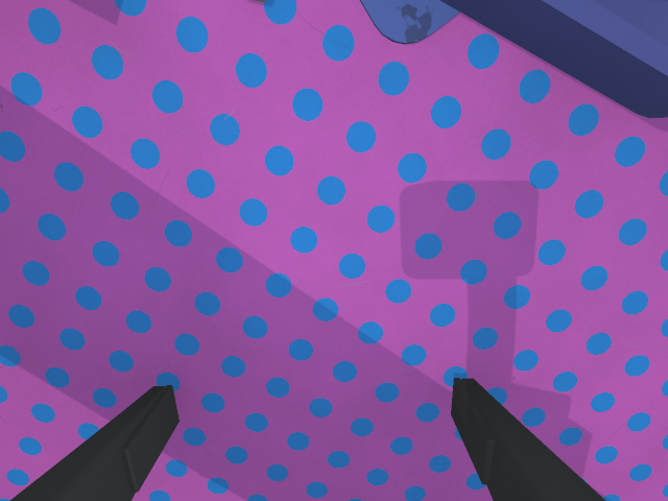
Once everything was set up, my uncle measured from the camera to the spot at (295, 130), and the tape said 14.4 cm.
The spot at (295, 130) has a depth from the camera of 14.4 cm.
